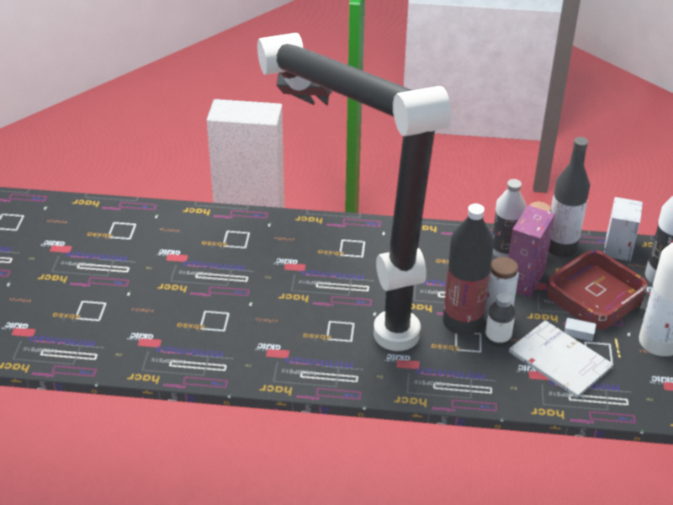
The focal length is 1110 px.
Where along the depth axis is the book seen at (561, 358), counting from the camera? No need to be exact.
230cm.
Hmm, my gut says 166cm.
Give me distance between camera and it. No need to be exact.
230cm.
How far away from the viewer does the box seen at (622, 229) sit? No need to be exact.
250cm.
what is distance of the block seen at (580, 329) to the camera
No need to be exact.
235cm.
